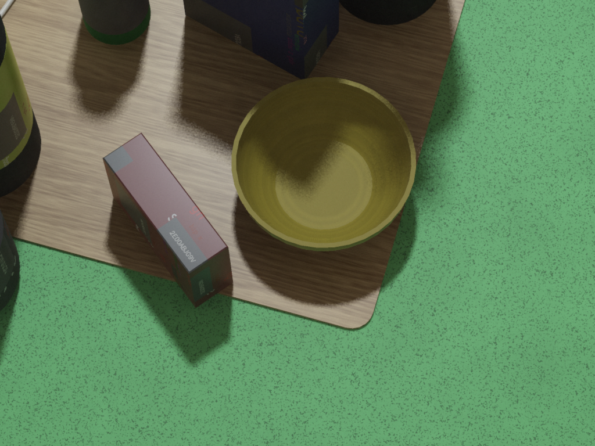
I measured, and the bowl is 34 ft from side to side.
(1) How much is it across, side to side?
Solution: It looks closer to 0.4 ft, so I'd double-check that 34 ft.
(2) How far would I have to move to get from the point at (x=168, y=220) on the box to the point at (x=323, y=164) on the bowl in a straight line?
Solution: 0.4 ft.
